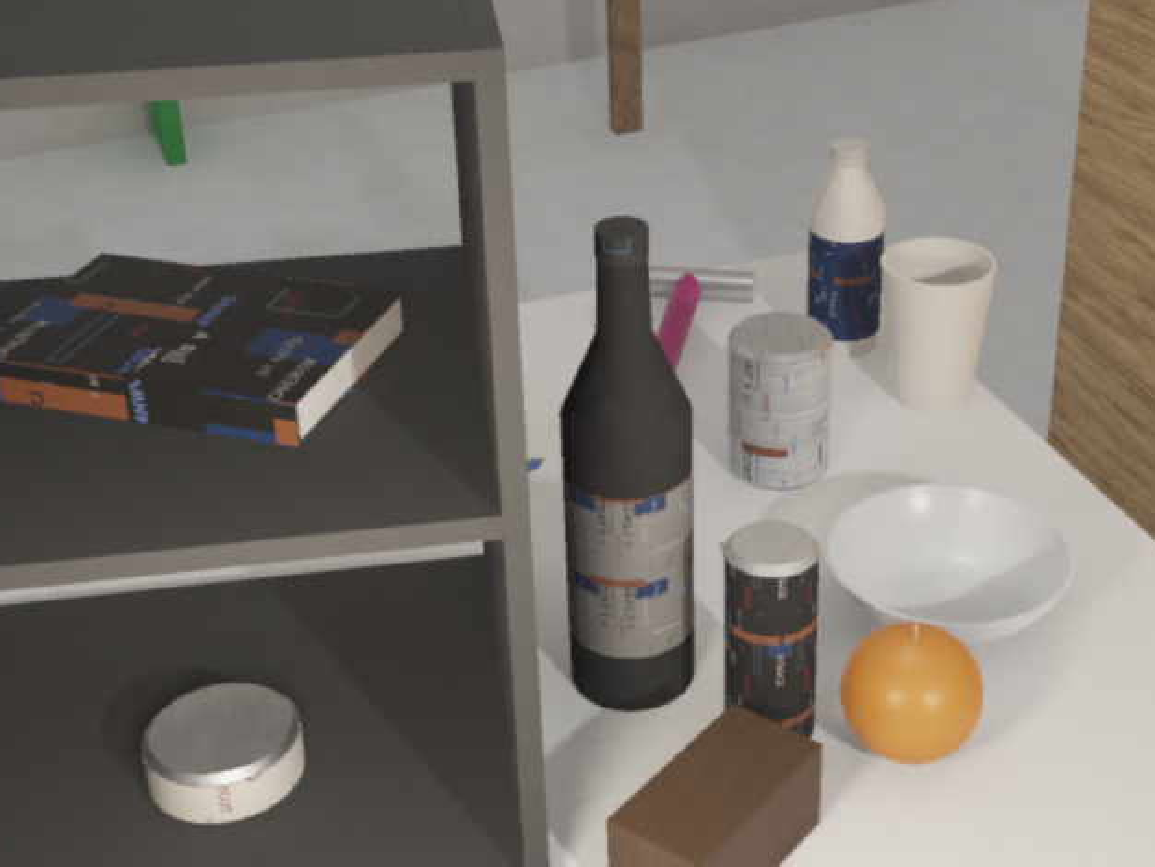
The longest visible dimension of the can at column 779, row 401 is 12.6 centimeters.
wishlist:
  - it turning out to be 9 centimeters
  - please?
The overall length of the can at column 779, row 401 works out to 12.6 centimeters.
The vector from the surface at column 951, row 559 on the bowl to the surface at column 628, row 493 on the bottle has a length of 29.4 centimeters.
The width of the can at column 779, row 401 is 7.1 centimeters.
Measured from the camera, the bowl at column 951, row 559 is 123.2 centimeters away.
